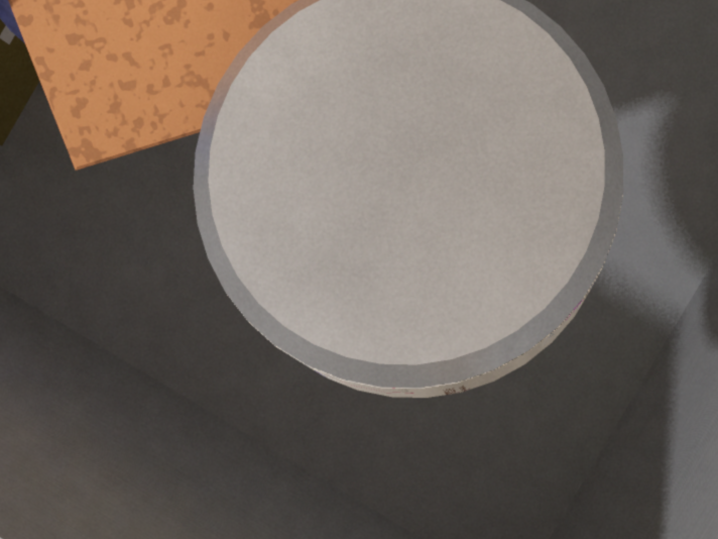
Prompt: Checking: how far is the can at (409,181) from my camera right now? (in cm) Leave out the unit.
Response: 22.3

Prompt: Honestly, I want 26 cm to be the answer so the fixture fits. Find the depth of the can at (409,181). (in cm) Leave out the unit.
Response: 22.3

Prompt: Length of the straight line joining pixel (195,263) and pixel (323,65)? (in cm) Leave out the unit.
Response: 19.2

